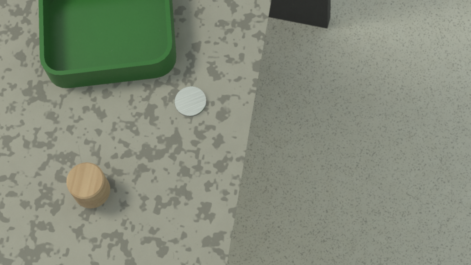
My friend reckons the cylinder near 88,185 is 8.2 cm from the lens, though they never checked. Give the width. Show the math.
Depth ≈ 74.3 cm
Opposite edges: (72, 195), (104, 174)
Span in pixels = √((104 - 72)² + (195 - 174)²) = 38 px
Focal length ≈ 1030 px
True span = depth × span in pixels / focal length = 74.3 × 38 / 1030 = 2.7 cm
